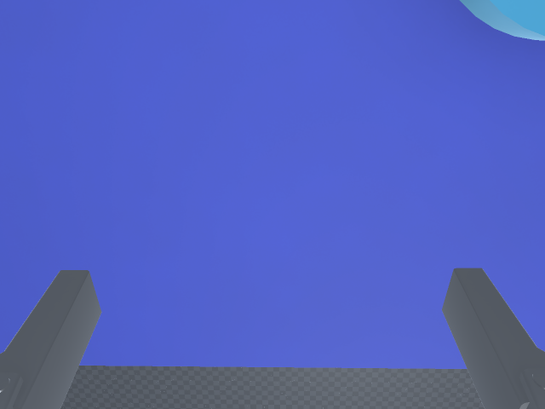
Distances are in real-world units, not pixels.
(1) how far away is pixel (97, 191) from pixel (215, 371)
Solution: ~111.7 cm
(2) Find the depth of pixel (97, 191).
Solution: ~20.2 cm
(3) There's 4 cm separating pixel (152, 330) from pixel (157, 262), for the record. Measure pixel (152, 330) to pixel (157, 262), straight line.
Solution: 4 cm
